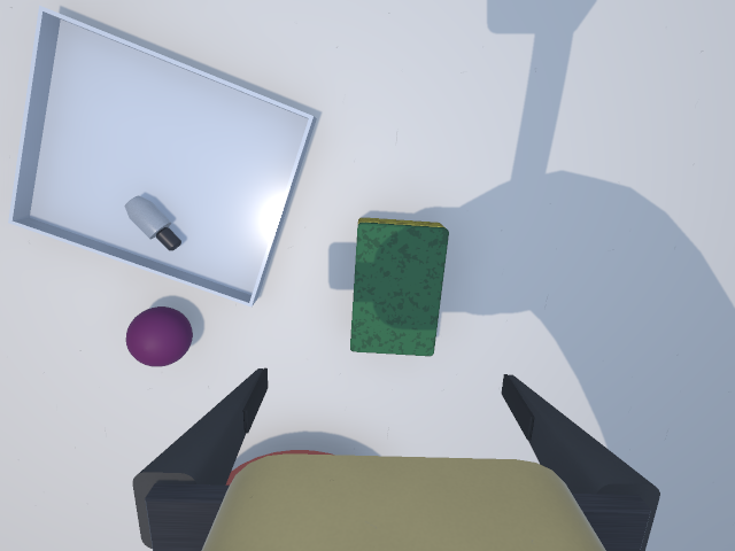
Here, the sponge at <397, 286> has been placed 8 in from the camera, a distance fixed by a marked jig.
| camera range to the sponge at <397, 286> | 8 in |
